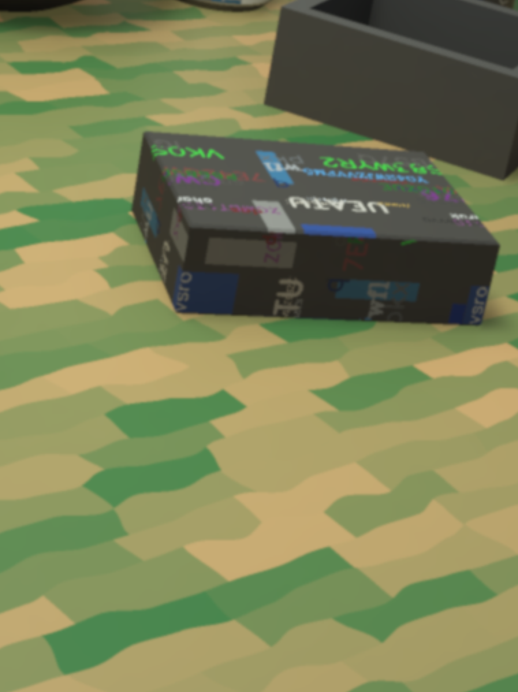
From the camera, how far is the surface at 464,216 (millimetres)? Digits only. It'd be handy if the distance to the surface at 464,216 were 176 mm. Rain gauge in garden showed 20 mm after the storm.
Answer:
535
